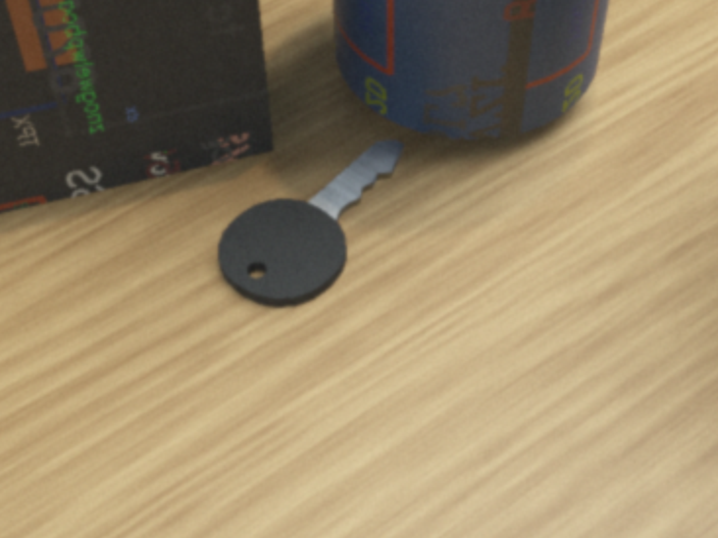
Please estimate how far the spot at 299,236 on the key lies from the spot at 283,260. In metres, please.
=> 0.007 m
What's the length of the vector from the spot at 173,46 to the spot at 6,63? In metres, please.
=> 0.031 m
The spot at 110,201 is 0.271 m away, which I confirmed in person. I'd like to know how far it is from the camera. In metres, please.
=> 0.271 m
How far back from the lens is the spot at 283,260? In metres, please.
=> 0.256 m
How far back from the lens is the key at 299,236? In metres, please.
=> 0.26 m
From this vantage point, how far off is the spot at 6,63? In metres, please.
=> 0.239 m
